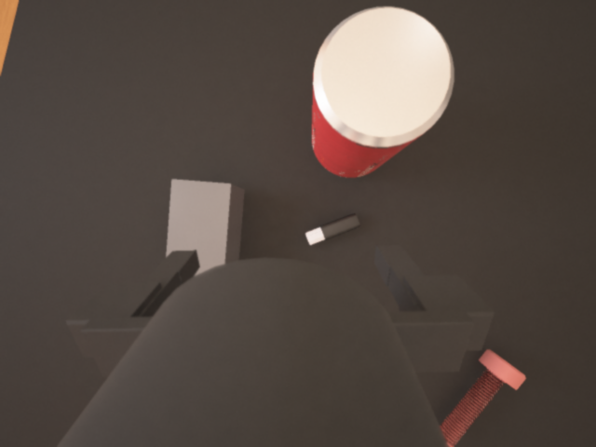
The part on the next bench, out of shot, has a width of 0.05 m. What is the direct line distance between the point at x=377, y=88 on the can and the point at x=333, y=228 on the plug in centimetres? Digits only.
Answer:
12.5
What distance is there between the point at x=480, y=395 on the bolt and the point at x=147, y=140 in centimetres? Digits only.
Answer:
38.7
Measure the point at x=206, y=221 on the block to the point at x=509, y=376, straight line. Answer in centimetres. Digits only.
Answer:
28.2
